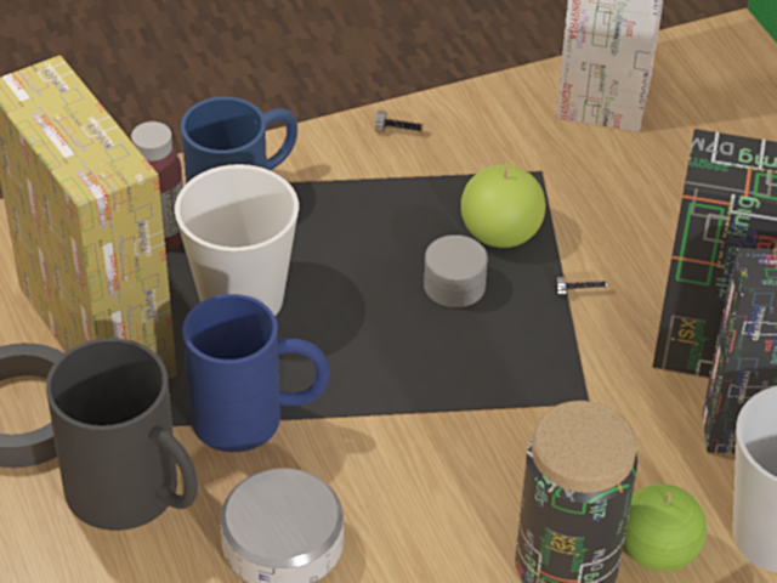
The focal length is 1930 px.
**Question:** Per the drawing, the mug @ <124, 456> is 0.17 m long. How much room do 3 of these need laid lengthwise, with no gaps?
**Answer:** Going by the figure you gave, it's 0.51 m.

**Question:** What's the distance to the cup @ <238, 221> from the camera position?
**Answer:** The camera depth at the cup @ <238, 221> is 1.86 m.

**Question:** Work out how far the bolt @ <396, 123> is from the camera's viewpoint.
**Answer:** The z-distance from the camera to the bolt @ <396, 123> is 2.03 m.

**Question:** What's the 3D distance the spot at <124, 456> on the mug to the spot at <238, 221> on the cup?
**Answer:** Going straight from the spot at <124, 456> on the mug to the spot at <238, 221> on the cup covers 0.33 m.

